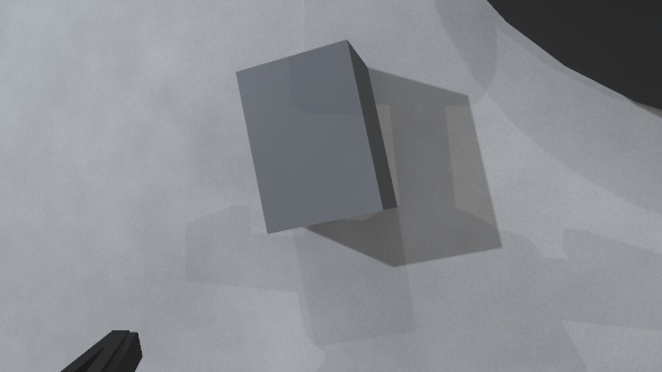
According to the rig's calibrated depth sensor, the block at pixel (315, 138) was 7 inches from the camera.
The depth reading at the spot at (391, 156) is 8 inches.
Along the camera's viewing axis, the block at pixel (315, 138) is 7 inches out.
